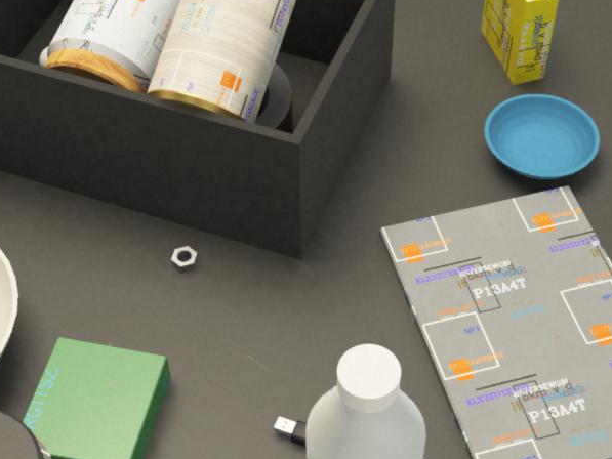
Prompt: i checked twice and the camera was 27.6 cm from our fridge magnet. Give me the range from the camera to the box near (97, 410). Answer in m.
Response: 0.741 m

